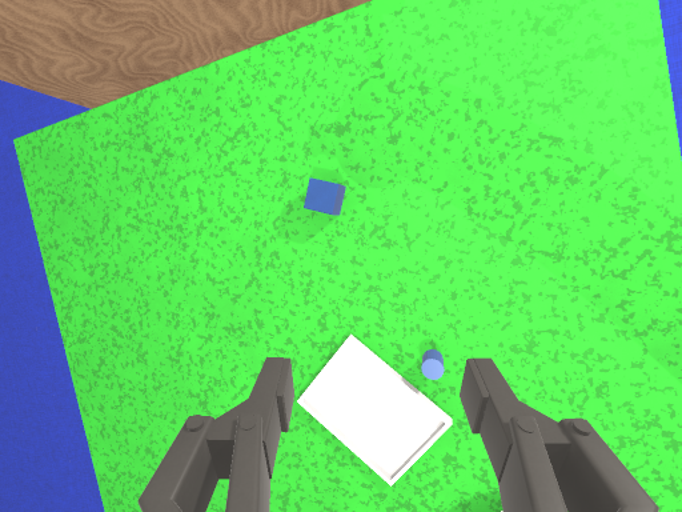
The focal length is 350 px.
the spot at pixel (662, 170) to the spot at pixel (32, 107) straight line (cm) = 193.3
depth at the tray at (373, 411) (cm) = 38.8
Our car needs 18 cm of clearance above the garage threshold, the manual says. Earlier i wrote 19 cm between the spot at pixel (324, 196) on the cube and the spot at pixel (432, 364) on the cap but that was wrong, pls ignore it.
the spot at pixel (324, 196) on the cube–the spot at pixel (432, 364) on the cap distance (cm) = 19.8
